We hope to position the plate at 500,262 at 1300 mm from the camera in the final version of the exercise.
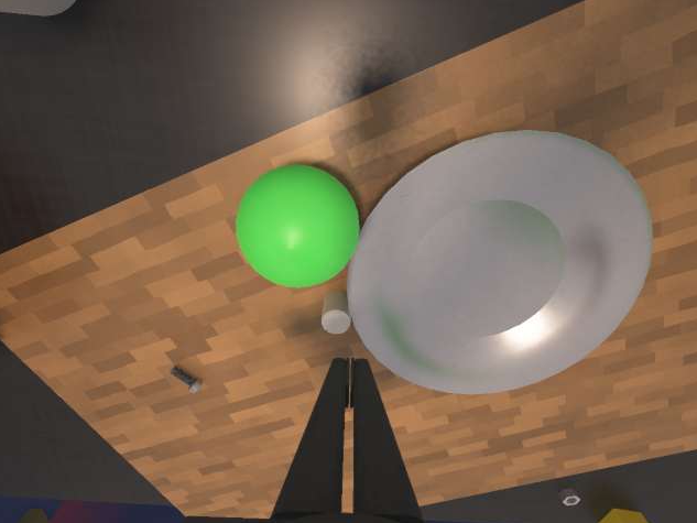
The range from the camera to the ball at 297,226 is 129 mm.
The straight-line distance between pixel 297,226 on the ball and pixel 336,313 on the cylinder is 71 mm.
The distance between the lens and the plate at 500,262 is 191 mm.
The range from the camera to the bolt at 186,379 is 229 mm.
